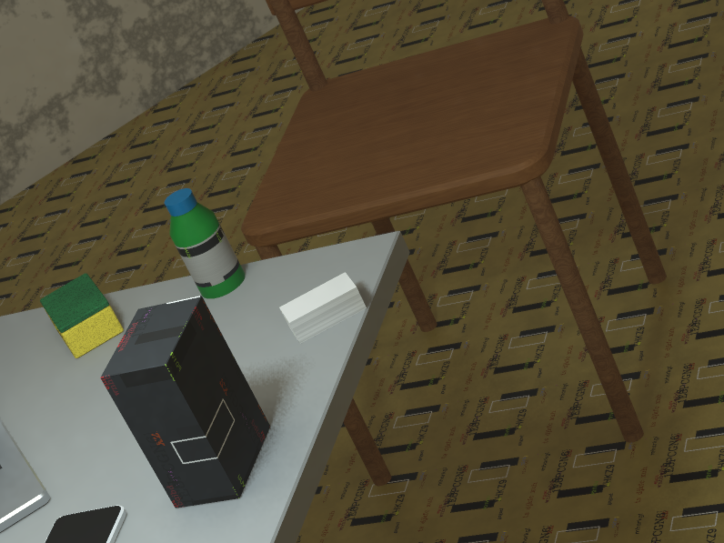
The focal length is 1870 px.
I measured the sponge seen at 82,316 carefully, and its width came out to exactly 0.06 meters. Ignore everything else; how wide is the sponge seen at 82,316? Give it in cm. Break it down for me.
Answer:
Physical size ≈ 6.0 cm (your figure)
No estimate is needed, so the answer is 6.0 cm.
